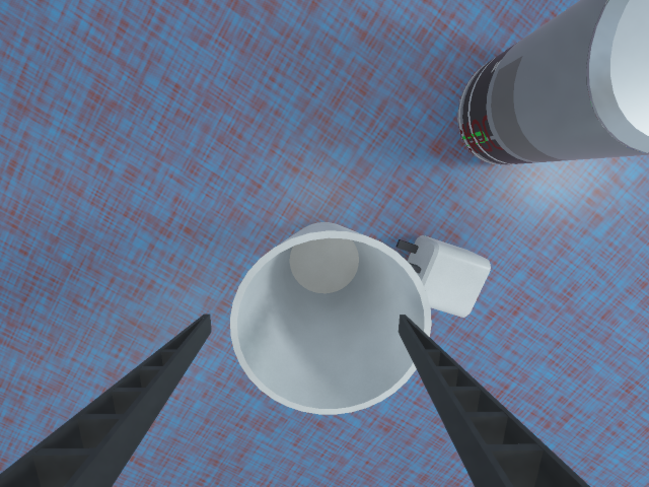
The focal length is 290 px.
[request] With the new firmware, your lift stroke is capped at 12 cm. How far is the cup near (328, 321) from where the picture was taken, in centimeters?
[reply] 19.8
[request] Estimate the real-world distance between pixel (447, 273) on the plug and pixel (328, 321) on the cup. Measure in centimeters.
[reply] 8.7
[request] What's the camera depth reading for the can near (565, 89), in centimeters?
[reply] 11.9
